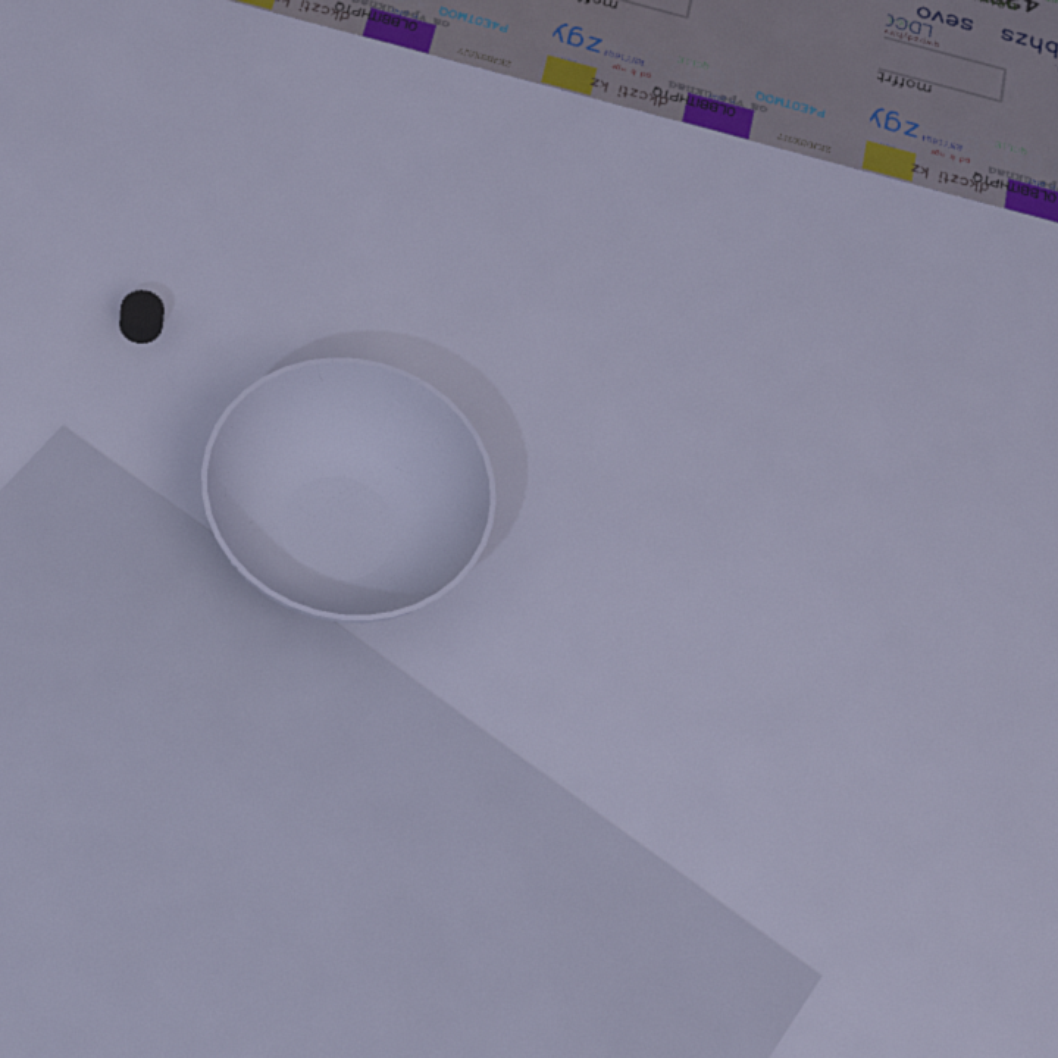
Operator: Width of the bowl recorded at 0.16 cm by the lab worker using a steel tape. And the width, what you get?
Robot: 0.16 cm can't be right. It looks like about 0.16 meters.
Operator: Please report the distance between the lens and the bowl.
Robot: 1.26 meters
